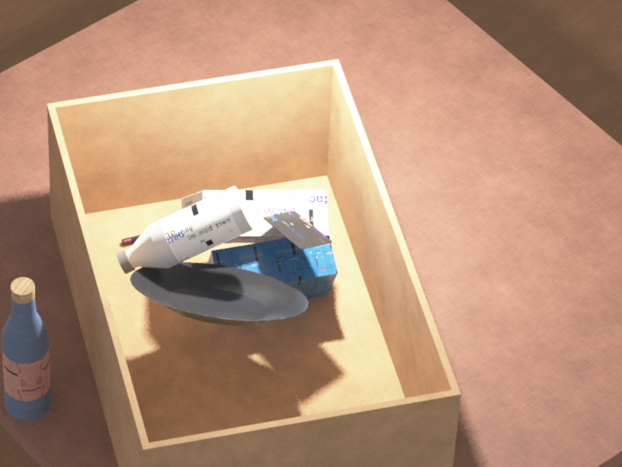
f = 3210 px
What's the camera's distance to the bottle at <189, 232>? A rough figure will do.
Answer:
Approx. 414 centimetres.
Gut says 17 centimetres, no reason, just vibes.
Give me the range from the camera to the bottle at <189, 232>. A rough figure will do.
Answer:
Approx. 414 centimetres.
